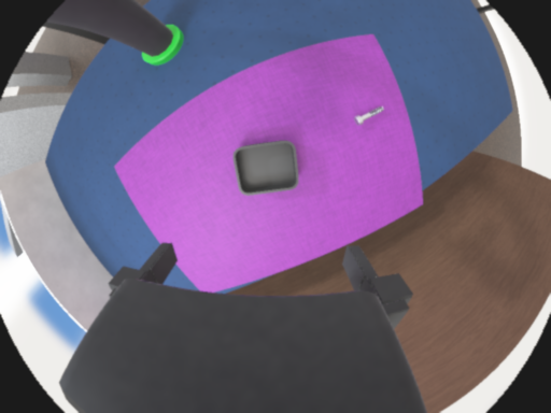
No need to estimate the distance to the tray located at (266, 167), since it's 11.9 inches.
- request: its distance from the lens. 11.9 inches
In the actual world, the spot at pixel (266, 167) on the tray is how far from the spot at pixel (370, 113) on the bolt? 8.2 inches
